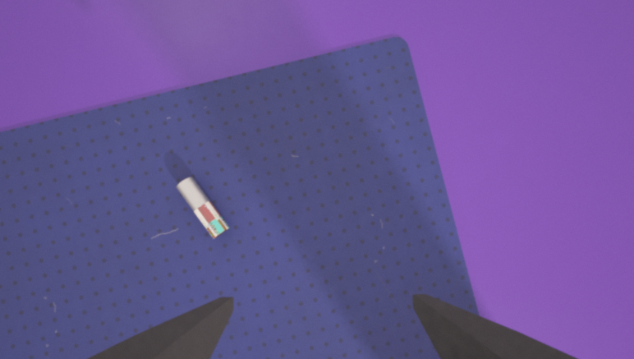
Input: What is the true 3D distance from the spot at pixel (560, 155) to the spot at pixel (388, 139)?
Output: 14.4 centimetres
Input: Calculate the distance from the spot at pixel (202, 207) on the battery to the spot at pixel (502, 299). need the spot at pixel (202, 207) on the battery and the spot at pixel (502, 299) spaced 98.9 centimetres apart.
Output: 25.1 centimetres
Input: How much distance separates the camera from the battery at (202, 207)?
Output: 25 centimetres
